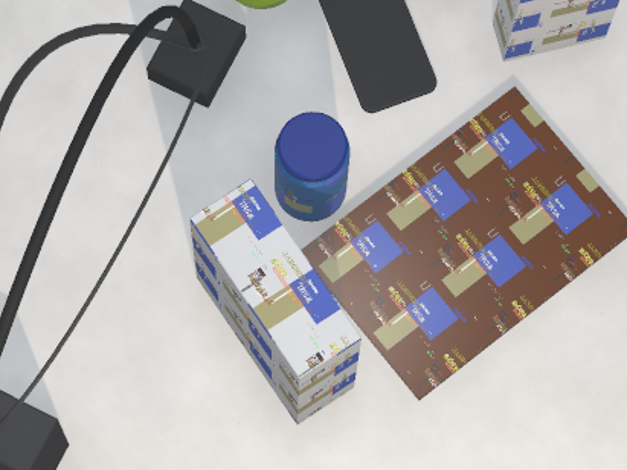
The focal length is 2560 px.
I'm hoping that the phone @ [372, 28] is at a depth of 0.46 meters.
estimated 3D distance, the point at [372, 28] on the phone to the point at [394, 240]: 0.2 meters.
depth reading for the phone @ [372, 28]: 2.33 meters.
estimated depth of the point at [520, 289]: 2.27 meters.
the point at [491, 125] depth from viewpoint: 2.31 meters.
